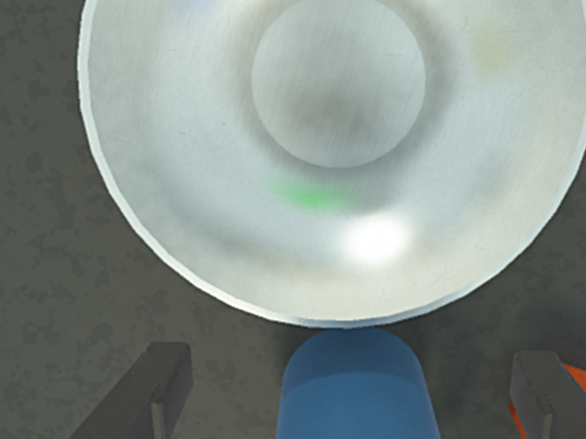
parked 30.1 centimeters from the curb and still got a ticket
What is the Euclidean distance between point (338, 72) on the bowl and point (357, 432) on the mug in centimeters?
About 12.8 centimeters.
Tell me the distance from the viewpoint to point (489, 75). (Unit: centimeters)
19.7 centimeters from the camera.
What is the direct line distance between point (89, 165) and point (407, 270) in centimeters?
Roughly 13.4 centimeters in a straight line.
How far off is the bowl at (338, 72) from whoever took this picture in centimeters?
About 20.8 centimeters.
